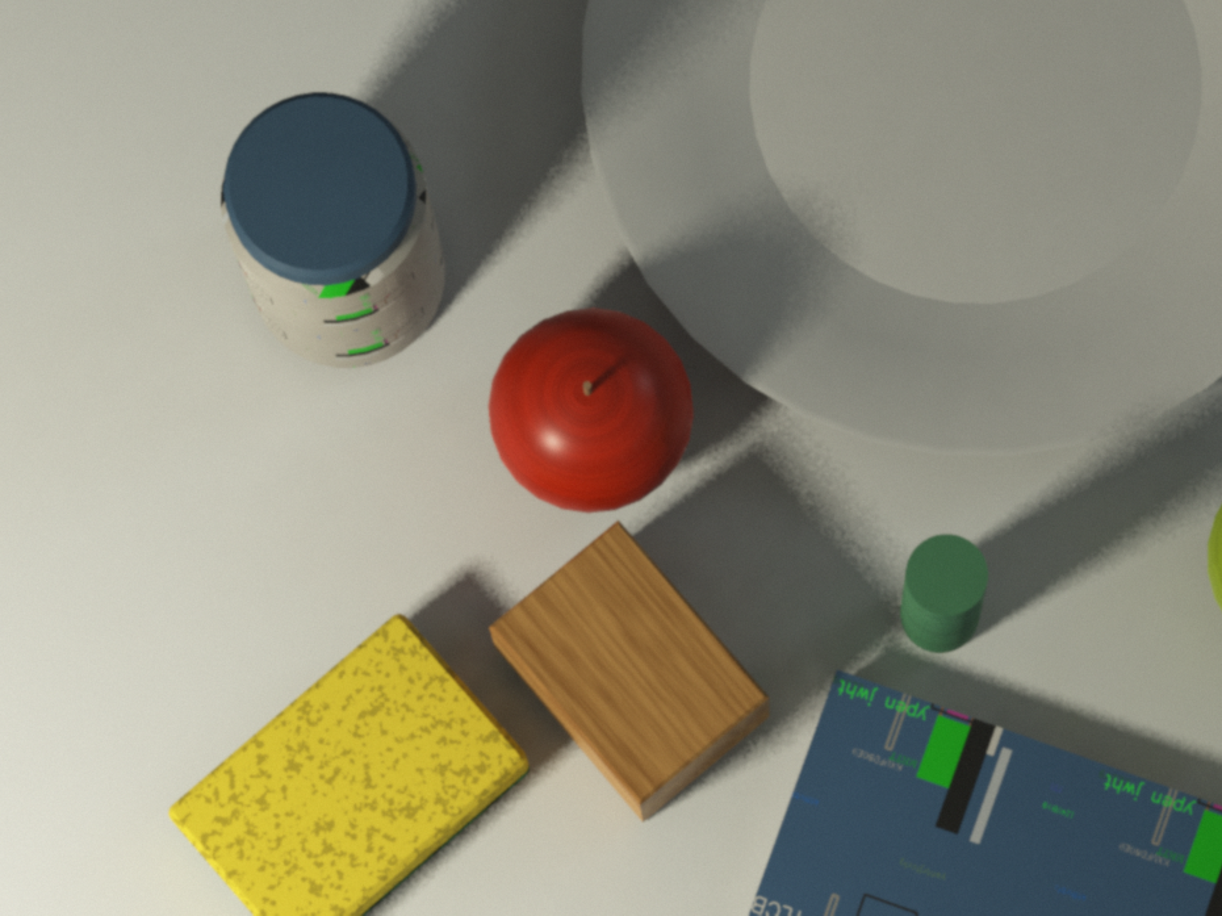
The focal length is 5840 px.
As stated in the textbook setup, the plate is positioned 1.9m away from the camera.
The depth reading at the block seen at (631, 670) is 1.82m.
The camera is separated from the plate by 1.9m.
